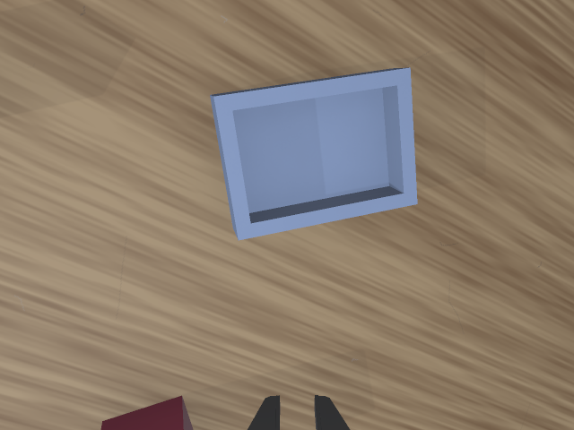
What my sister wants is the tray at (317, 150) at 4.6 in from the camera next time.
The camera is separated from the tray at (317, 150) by 9.6 in.
